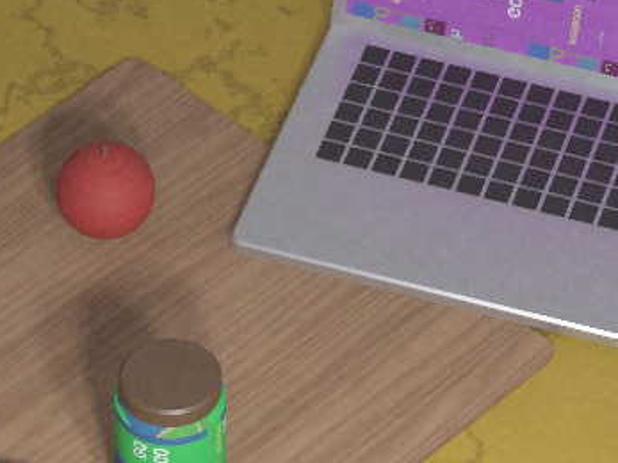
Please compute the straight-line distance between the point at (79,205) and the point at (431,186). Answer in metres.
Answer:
0.23
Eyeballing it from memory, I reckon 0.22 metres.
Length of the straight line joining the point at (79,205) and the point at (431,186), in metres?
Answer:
0.23
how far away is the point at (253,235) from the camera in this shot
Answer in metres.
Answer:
2.96
